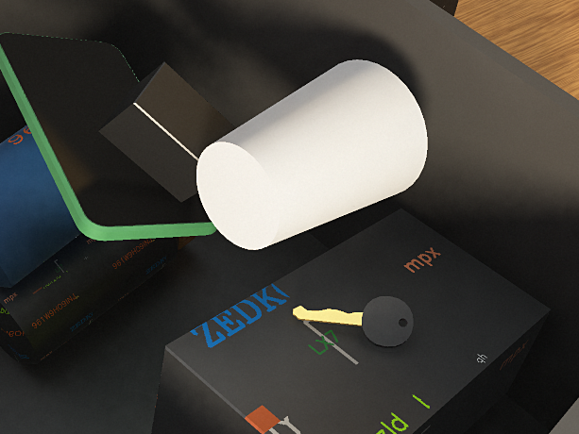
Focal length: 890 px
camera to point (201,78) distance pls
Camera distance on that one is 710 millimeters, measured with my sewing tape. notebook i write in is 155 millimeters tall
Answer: 710 millimeters
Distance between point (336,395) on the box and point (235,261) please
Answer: 268 millimeters
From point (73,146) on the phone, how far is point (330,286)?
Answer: 166 millimeters
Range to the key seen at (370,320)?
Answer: 490 millimeters
